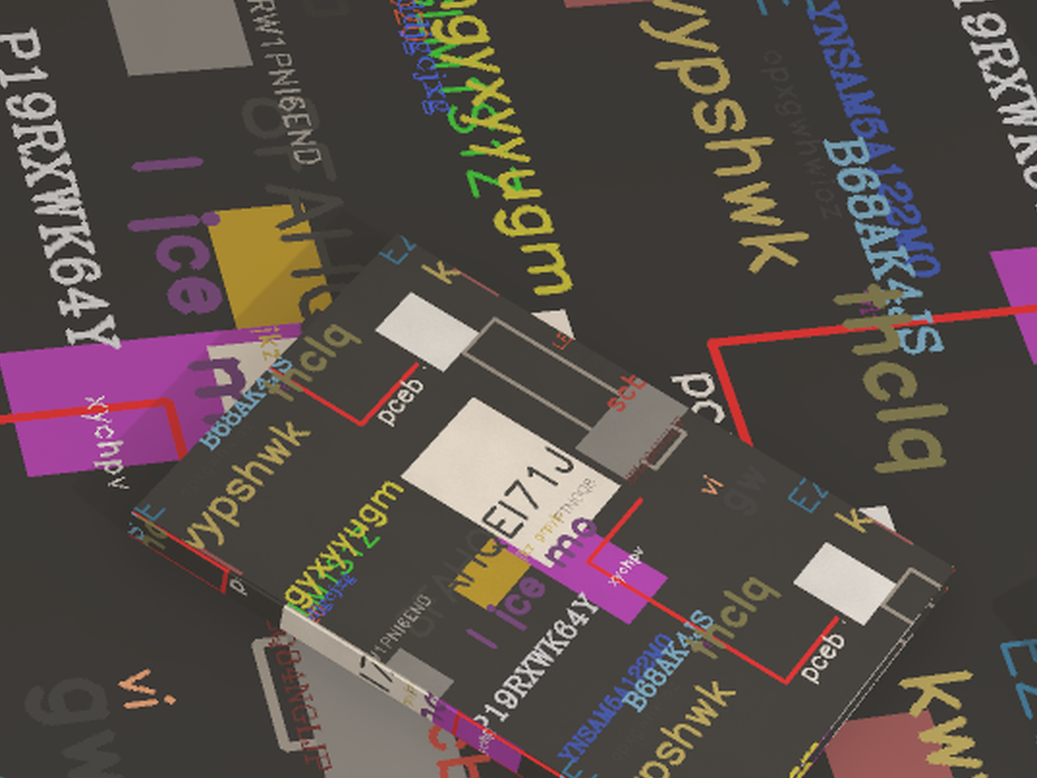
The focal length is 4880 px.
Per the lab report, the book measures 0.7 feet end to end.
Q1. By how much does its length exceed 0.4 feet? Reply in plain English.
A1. That would be 0.3 feet.

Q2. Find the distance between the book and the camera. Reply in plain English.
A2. 4.9 feet from the camera.

